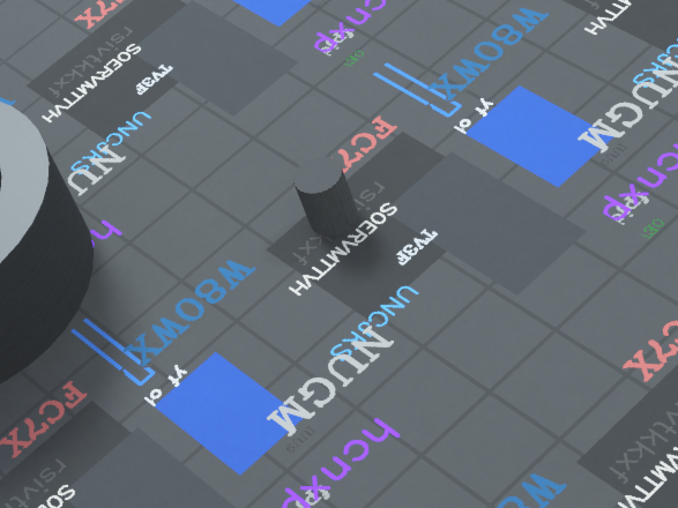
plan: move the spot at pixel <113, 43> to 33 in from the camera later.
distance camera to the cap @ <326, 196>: 29.4 in.
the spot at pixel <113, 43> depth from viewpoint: 34 in.
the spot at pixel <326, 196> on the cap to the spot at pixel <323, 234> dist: 0.8 in.
